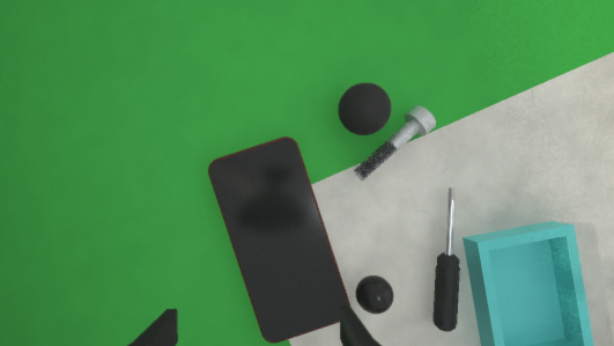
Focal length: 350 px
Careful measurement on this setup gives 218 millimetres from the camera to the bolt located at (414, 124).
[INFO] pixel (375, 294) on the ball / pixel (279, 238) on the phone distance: 65 millimetres
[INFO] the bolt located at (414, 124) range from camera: 218 millimetres
